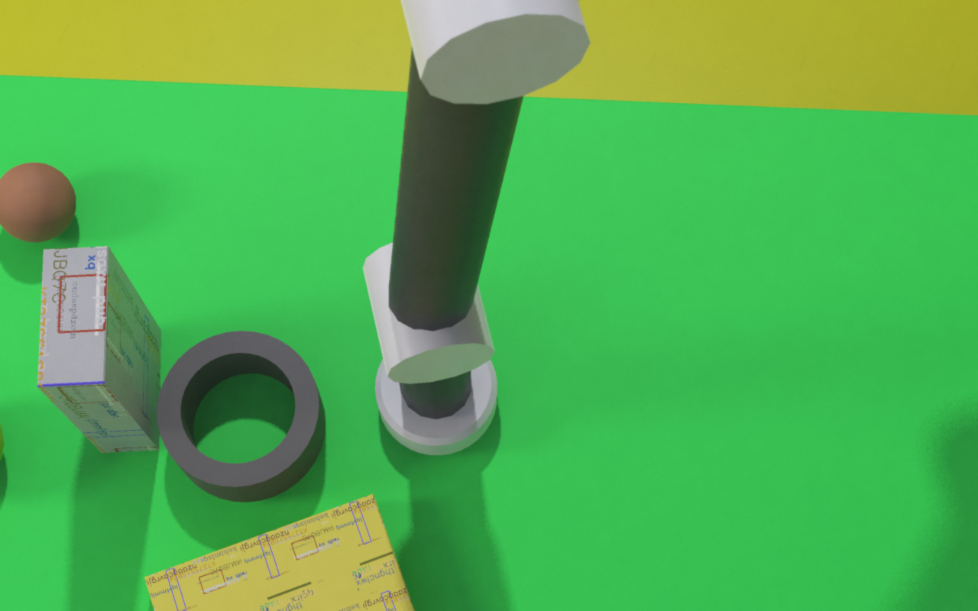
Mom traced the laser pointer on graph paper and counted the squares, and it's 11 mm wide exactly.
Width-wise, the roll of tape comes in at 106 mm.
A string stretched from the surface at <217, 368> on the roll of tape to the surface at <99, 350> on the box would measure 145 mm.
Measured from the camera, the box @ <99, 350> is 913 mm away.
